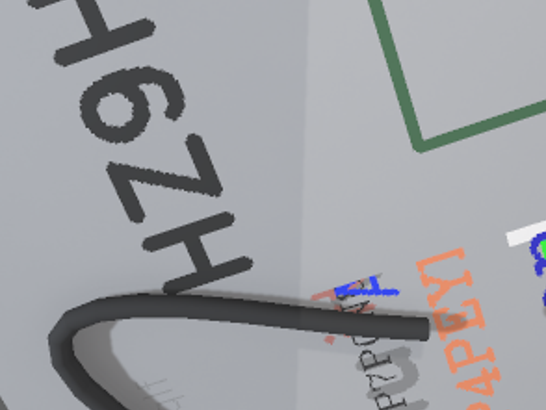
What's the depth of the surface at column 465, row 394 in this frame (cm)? 14.3
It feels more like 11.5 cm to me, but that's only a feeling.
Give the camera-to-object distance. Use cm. 14.3
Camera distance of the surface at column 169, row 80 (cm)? 11.3
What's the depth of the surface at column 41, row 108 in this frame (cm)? 11.5
